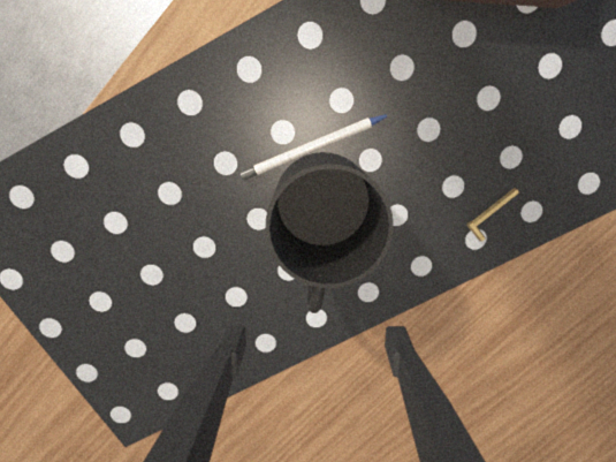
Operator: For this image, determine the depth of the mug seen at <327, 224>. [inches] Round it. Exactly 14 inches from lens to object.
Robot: 14 inches
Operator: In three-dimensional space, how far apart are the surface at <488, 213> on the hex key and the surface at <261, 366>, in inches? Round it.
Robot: roughly 10 inches
